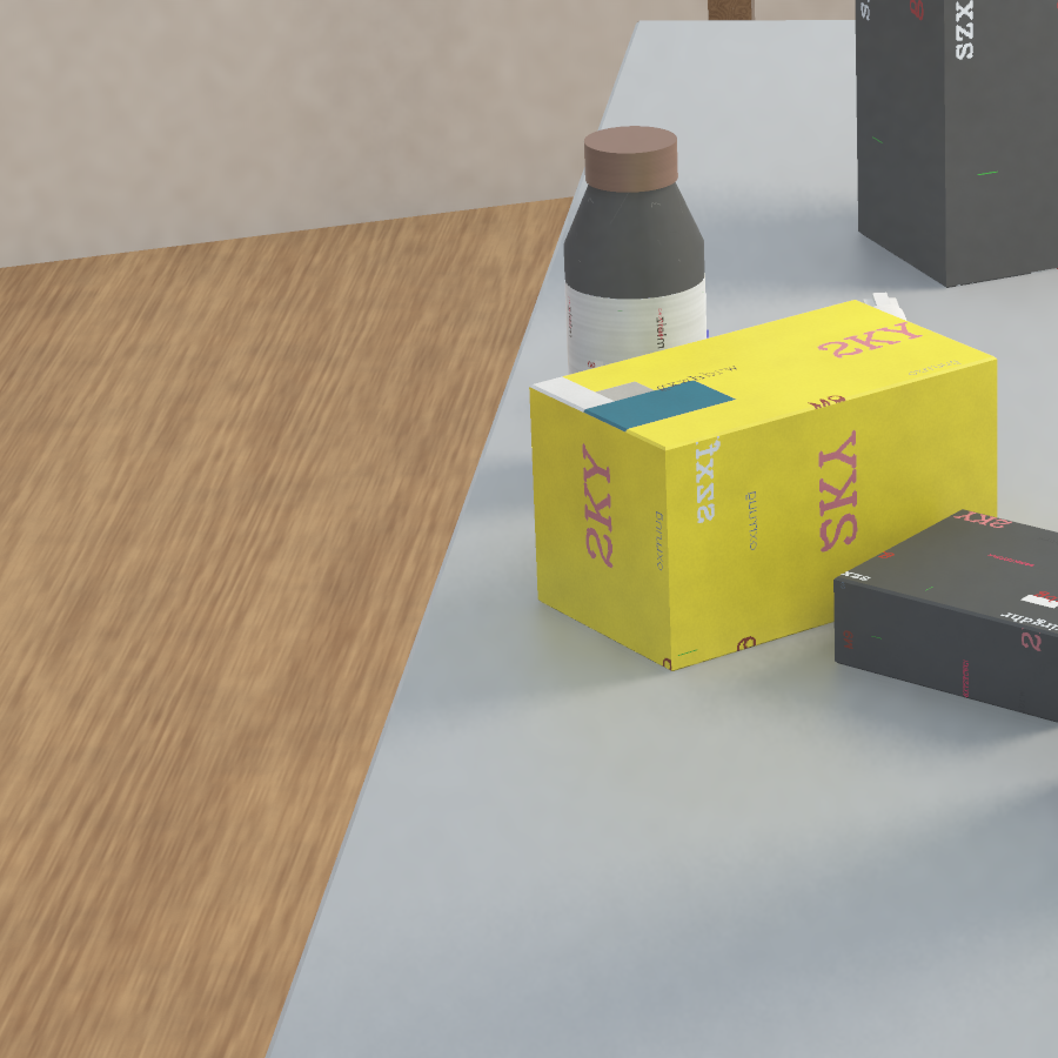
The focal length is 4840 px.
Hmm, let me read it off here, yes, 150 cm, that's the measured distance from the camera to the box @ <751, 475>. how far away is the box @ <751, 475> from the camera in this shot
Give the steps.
Distance ≈ 150.0 cm (your figure)
Answer: 150.0 cm
